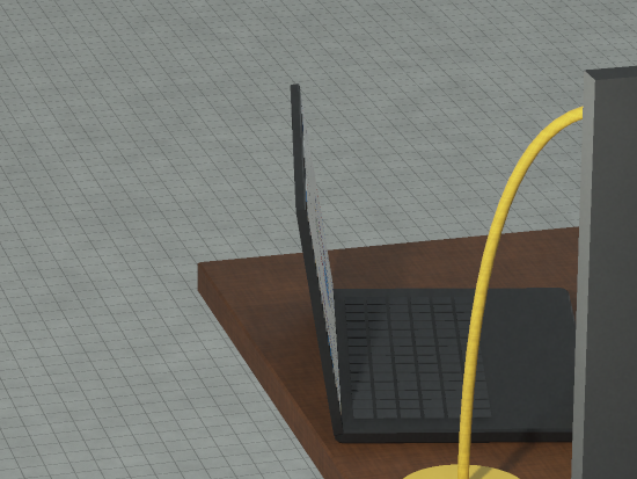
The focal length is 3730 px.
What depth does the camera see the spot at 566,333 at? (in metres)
Approximately 3.16 m
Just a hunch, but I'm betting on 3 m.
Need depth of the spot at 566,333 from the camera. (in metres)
Approximately 3.16 m
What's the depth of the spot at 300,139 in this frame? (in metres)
Approximately 3.06 m
